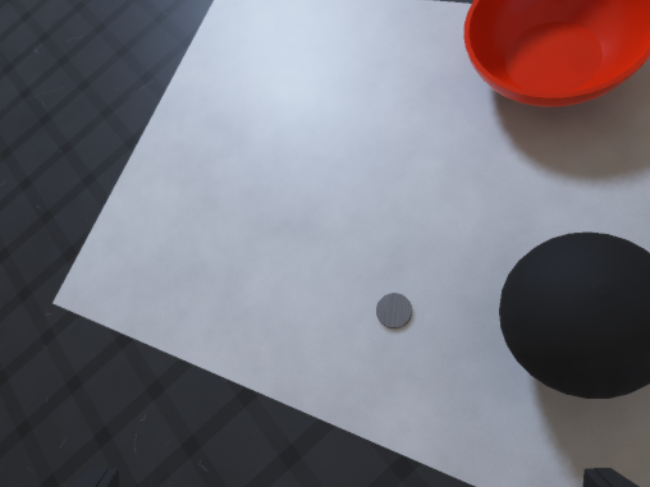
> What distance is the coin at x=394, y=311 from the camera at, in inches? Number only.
12
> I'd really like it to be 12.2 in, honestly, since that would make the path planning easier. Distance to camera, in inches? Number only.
12
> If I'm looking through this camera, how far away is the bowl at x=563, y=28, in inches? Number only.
13.5
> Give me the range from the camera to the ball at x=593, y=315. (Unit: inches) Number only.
8.4
